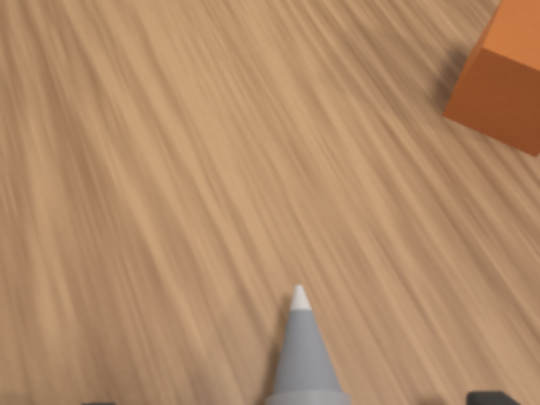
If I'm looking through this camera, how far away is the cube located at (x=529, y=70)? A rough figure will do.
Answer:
14 centimetres
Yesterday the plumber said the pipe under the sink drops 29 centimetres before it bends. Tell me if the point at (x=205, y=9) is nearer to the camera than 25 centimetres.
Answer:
yes
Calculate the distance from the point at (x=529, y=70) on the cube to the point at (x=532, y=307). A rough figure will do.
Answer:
6 centimetres
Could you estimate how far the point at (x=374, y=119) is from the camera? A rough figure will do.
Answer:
16 centimetres
